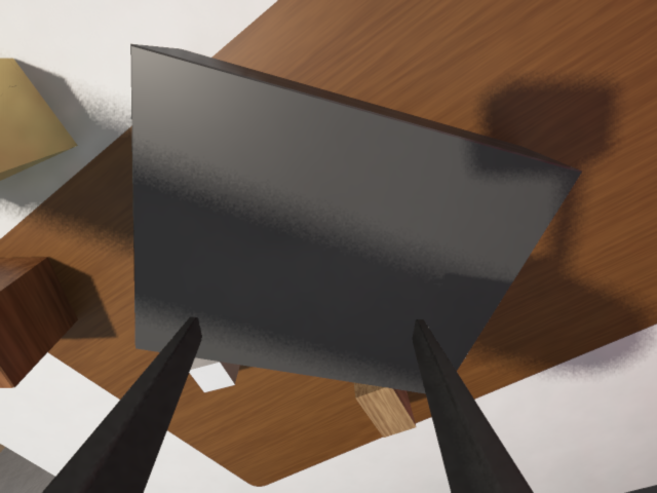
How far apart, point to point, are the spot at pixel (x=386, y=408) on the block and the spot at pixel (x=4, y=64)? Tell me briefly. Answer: Roughly 0.36 m.
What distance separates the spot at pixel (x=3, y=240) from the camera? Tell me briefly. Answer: Somewhere near 0.25 m.
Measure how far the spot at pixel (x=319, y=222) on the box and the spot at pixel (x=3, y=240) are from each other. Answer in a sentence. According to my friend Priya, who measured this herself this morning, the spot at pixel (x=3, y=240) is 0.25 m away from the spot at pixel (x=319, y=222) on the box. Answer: The answer is 0.25 m.
